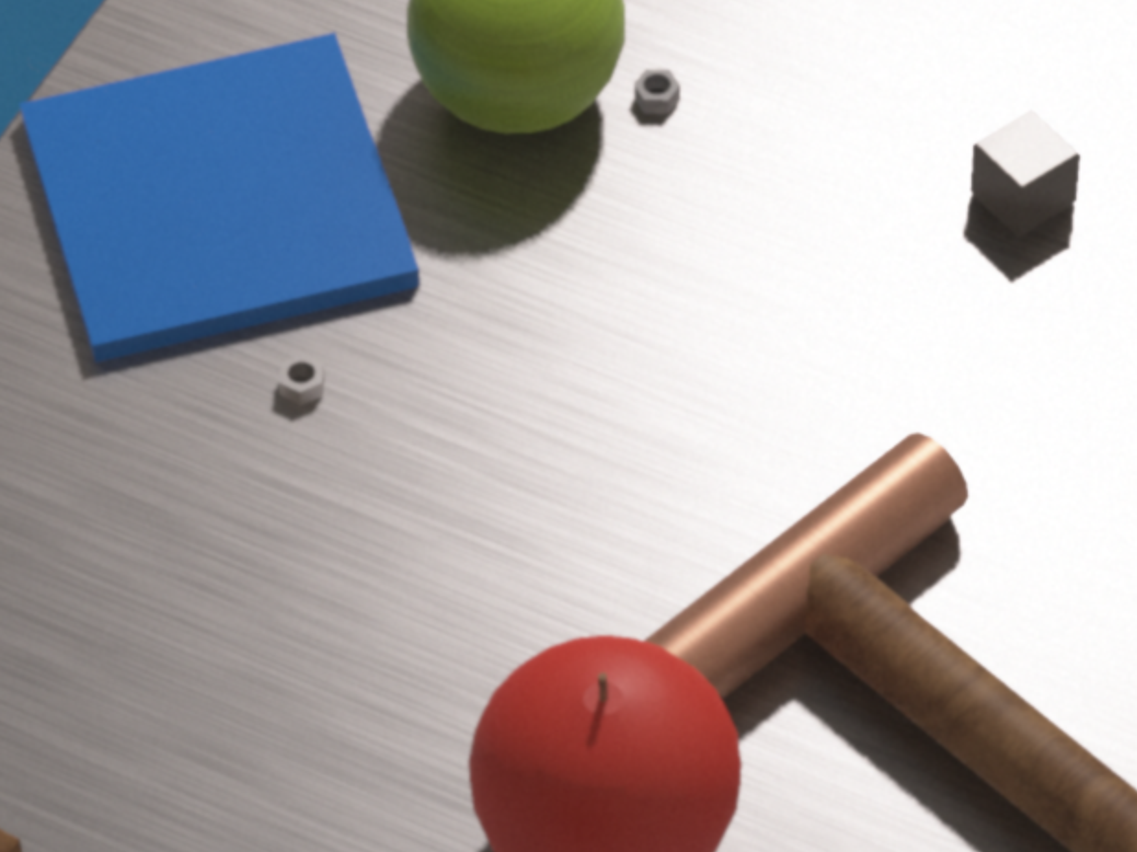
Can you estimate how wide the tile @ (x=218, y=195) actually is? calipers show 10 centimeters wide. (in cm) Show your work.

Actual span: about 10.0 cm, as given
No estimate is needed, so the answer is 10.0 cm.
